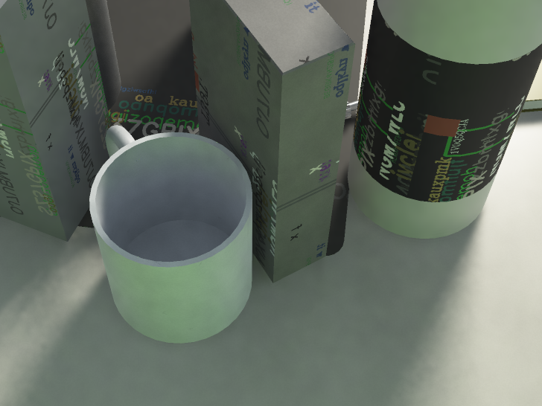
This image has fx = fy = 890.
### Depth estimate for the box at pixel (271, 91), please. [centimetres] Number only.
39

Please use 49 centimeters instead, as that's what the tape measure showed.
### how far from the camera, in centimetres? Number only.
49

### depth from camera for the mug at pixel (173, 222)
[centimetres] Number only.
68

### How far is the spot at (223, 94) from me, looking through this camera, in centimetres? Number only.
57

